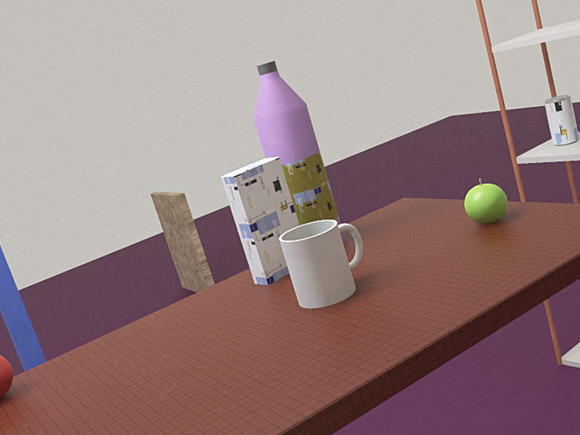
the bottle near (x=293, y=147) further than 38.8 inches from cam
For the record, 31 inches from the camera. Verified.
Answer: no
